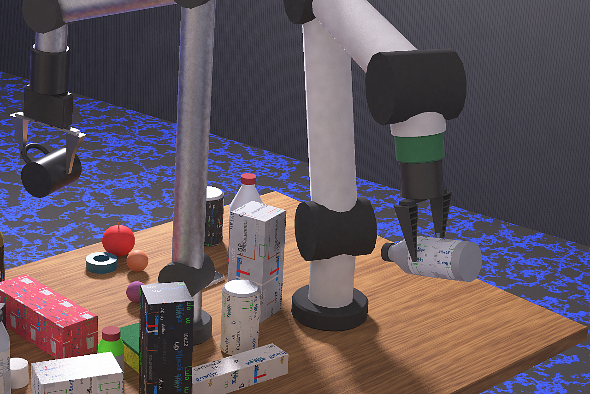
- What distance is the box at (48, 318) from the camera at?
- About 7.3ft.
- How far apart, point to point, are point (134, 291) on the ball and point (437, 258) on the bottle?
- About 2.2ft.
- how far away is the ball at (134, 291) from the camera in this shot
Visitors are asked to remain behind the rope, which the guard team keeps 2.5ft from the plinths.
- About 8ft.
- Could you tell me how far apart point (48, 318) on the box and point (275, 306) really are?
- About 1.4ft.
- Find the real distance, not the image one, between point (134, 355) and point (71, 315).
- About 0.4ft.
